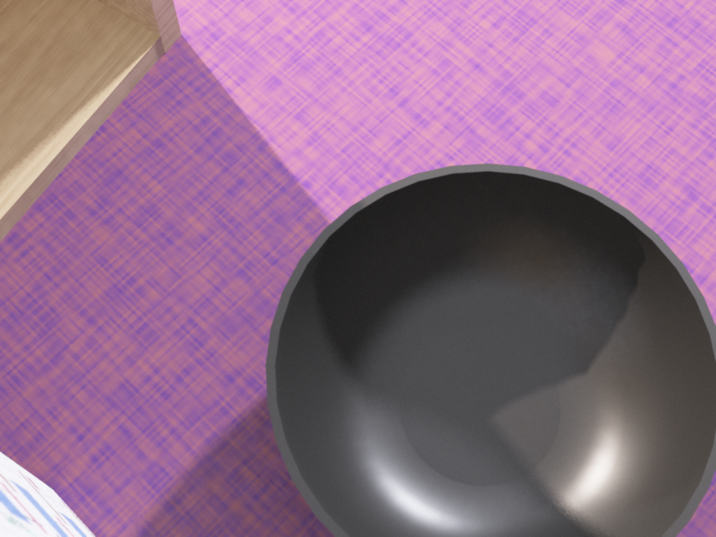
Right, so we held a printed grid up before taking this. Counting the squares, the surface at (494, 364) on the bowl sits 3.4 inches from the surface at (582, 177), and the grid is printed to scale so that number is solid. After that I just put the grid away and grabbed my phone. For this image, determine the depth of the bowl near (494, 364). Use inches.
around 14.7 inches

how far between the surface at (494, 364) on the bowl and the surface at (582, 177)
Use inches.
3.4 inches

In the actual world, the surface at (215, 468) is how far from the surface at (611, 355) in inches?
around 5.6 inches

